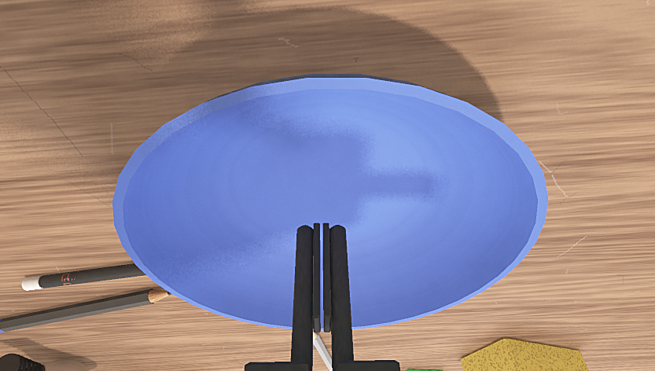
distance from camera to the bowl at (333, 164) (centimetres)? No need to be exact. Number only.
15
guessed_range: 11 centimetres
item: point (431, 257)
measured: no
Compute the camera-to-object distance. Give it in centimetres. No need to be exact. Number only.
18
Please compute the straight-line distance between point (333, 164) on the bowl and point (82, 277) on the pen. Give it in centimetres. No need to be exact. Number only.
16
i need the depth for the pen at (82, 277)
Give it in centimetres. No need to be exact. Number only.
21
